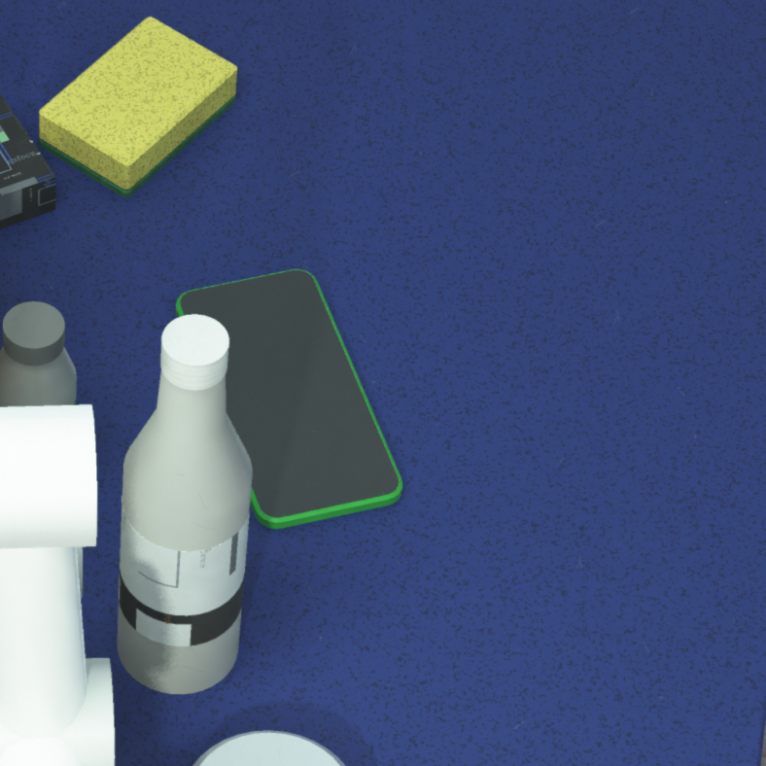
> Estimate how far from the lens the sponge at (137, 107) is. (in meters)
2.02
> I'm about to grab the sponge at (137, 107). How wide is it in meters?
0.07
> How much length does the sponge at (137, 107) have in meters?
0.1
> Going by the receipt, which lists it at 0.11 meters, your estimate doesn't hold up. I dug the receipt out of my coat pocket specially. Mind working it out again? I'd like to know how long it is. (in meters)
0.11
